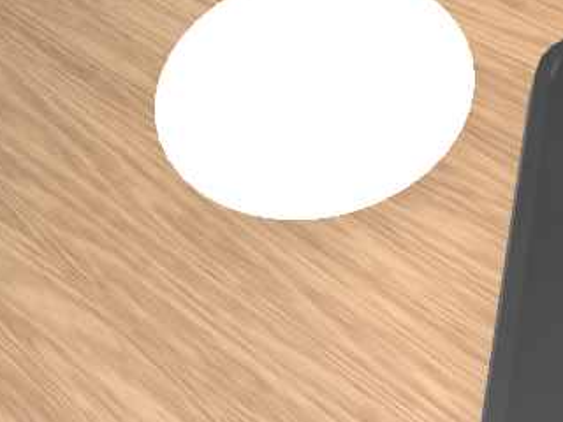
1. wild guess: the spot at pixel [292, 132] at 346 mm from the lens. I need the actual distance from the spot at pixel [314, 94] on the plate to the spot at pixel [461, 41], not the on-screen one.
Just about 83 mm.
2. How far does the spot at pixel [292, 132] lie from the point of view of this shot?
It's about 332 mm away.
